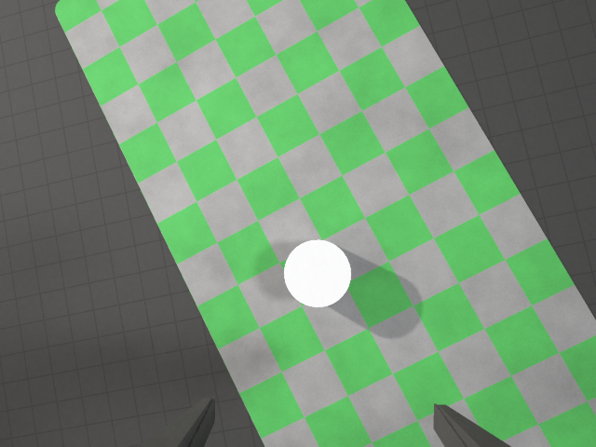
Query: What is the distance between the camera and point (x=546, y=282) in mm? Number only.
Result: 233
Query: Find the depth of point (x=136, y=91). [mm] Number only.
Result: 269
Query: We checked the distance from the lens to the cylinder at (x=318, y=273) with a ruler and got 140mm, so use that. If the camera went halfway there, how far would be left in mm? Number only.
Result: 70
